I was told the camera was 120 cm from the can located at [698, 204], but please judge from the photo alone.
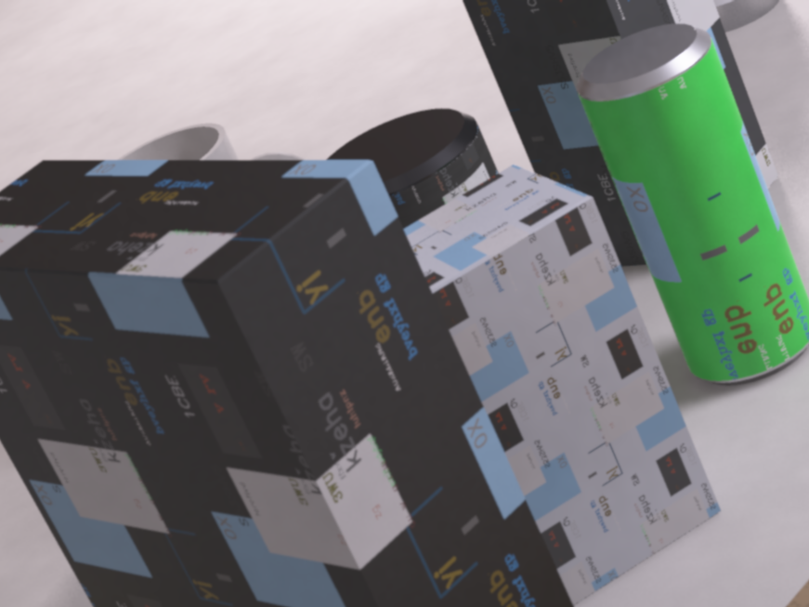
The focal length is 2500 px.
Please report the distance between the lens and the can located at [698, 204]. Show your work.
Real size ~ 14.0 cm
Endpoints: (633, 35), (761, 378)
Size in the image = sqrt((761 - 633)**2 + (378 - 35)**2) = 366 px
Distance from the camera = focal length * real size / size in the image = 2500 * 14.0 / 366 = 95.6 cm
